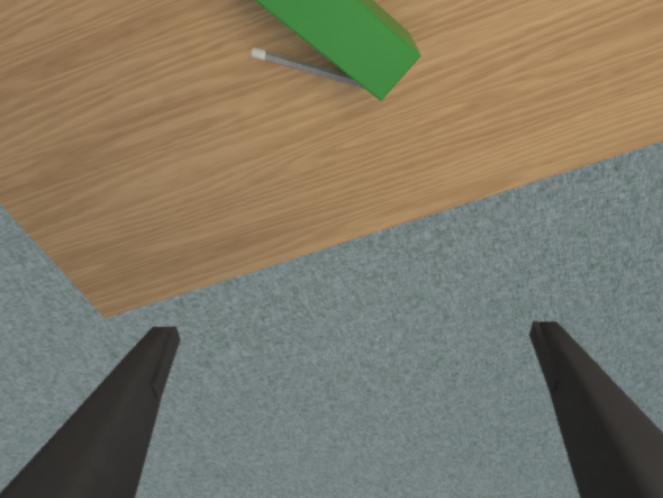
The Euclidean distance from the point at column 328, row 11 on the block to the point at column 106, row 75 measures 17.5 cm.
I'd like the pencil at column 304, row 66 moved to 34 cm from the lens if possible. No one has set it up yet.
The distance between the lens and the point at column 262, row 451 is 181.9 cm.
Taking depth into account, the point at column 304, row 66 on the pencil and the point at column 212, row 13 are 6.9 cm apart.
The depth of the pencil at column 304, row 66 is 37.2 cm.
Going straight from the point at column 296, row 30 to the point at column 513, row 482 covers 210.7 cm.
